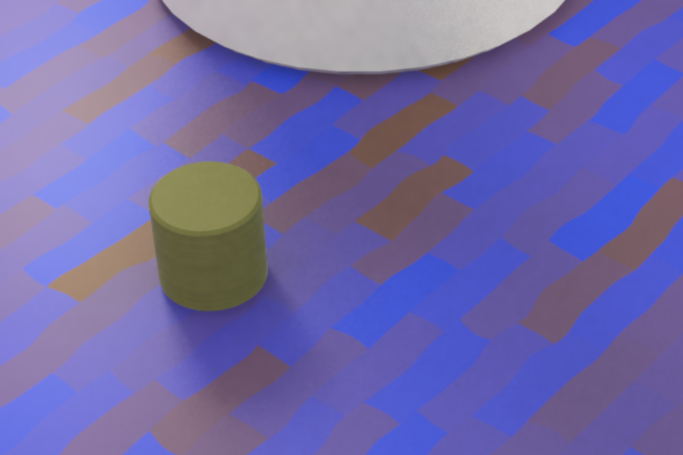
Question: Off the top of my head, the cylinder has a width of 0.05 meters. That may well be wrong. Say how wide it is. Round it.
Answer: Around 0.03 meters

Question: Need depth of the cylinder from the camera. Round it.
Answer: Around 0.37 meters

